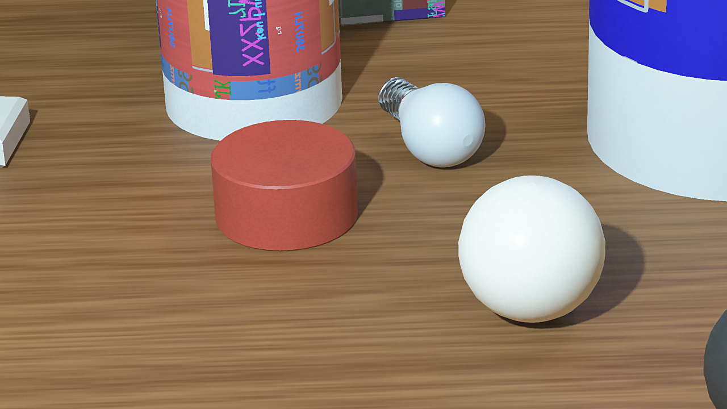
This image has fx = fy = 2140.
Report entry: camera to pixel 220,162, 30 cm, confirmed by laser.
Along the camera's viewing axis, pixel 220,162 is 30 cm out.
